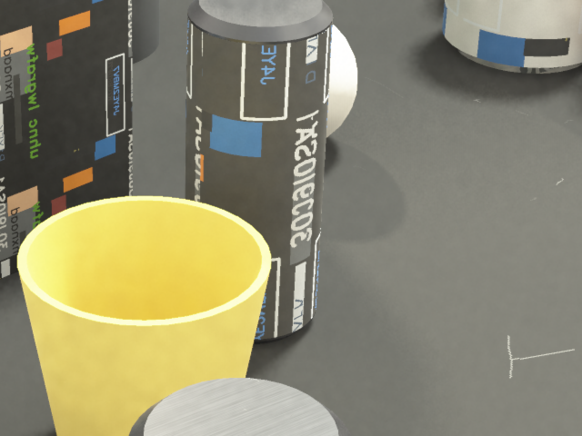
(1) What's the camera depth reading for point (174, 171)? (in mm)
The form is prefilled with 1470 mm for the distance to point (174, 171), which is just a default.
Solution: Approximately 790 mm.
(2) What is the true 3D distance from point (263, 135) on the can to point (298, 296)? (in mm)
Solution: Straight line: 75 mm.
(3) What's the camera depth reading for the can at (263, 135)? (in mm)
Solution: Looks like 618 mm.
